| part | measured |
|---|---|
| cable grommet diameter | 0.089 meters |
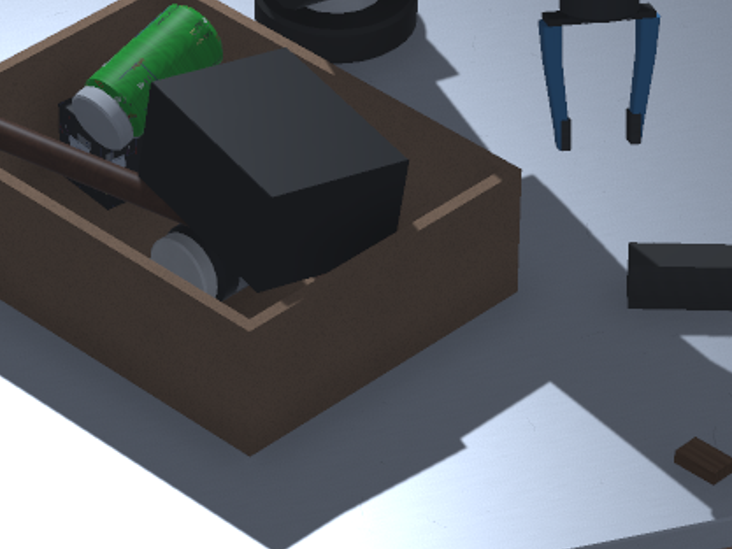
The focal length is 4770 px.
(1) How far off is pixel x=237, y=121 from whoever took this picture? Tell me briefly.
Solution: 3.68 meters.
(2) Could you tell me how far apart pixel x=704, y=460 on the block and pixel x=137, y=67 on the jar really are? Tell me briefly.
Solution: Roughly 0.57 meters.
